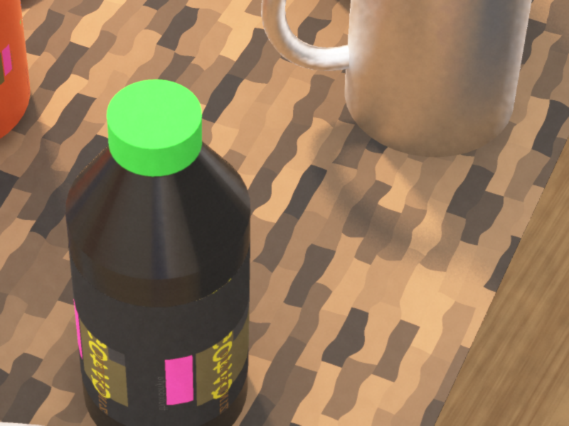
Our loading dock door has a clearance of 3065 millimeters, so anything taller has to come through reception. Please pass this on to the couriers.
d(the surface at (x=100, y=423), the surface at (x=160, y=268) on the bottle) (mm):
106
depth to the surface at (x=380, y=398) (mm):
709
